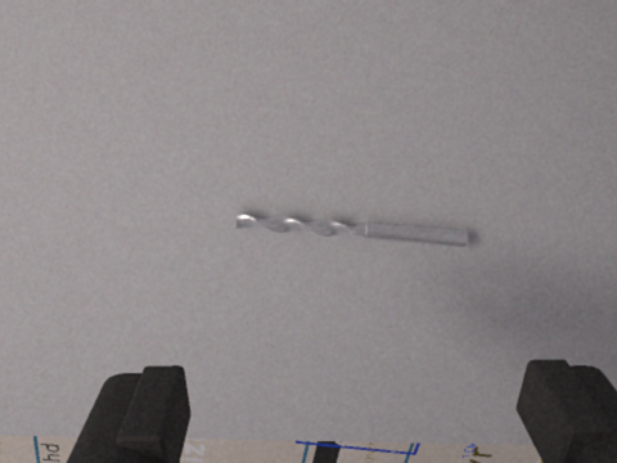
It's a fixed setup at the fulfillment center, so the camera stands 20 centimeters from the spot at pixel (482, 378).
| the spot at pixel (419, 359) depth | 19 centimeters |
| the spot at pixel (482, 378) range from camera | 20 centimeters |
